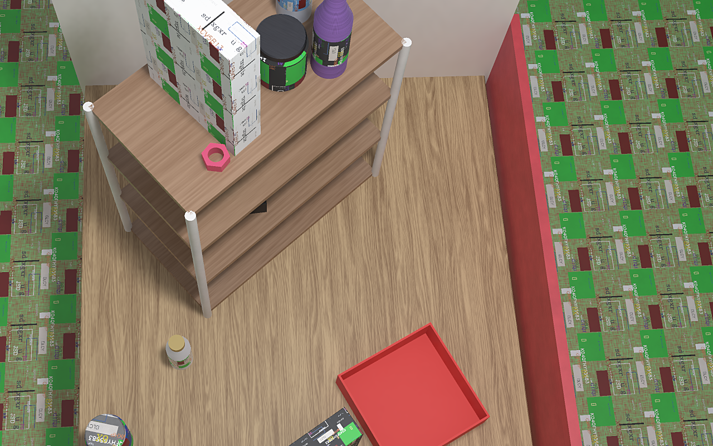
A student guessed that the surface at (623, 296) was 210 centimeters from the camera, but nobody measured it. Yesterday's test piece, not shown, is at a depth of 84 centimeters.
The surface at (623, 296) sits 289 centimeters from the camera.
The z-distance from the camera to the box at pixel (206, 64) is 146 centimeters.
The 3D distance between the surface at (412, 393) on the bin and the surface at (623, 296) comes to 101 centimeters.
